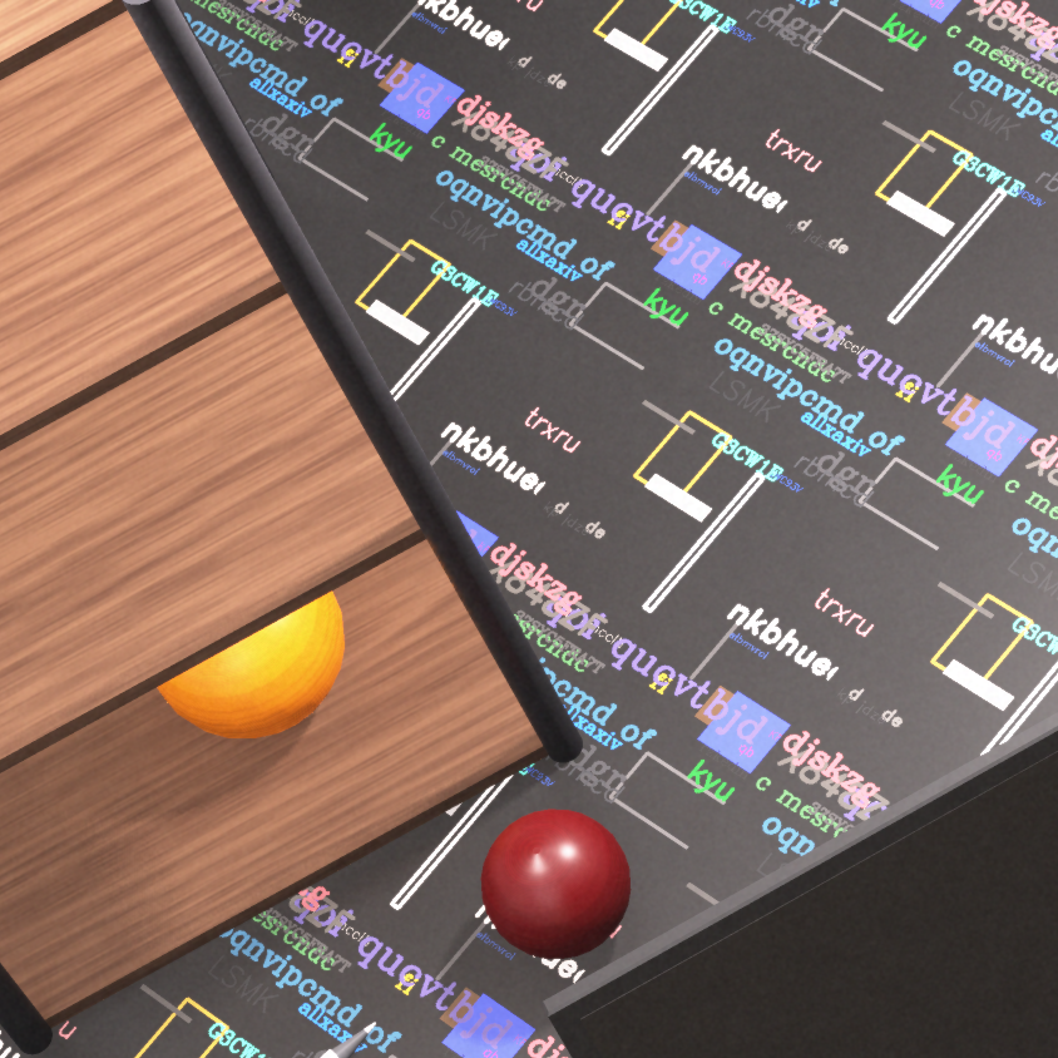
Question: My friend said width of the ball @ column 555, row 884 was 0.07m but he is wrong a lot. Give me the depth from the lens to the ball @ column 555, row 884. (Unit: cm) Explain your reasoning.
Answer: Physical size ≈ 5.6 cm
Edges: (481, 884), (629, 884)
Size in the image = 629 - 481 = 148 px
Focal length ≈ 6030 px
Depth = focal length · physical size / size in the image = 6030 · 5.6 / 148 = 228.2 cm
